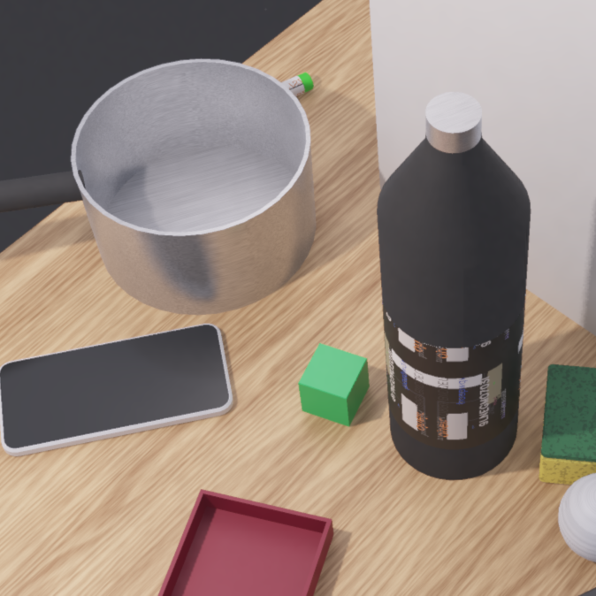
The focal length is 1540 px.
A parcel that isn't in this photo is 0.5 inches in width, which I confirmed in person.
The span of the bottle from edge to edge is 3.3 inches.
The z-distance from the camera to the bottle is 34.2 inches.
